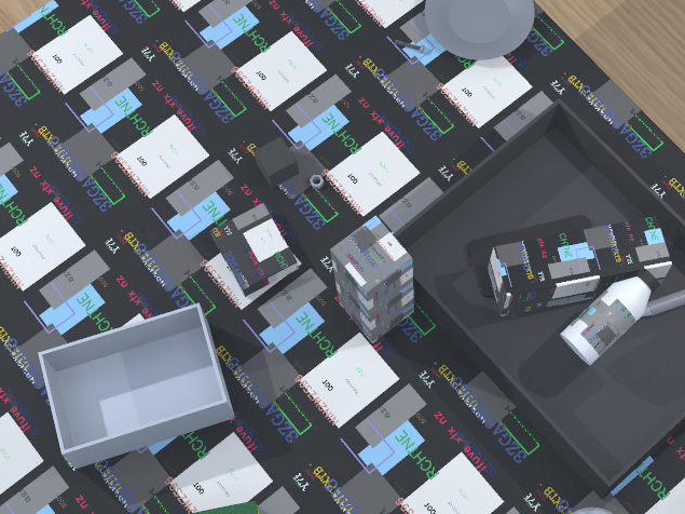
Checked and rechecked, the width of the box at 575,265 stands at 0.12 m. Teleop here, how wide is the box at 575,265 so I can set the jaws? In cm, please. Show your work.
Physical span ≈ 12.0 cm, as given
So the width is 12.0 cm.
